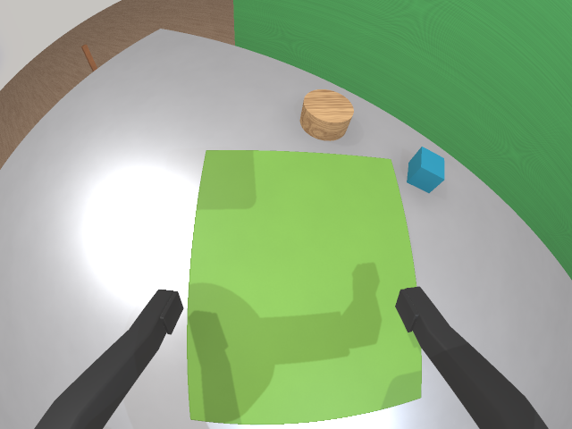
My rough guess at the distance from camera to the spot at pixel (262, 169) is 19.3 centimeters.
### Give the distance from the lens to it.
15.6 centimeters.

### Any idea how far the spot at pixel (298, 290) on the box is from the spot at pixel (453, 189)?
Around 24.9 centimeters, point to point.

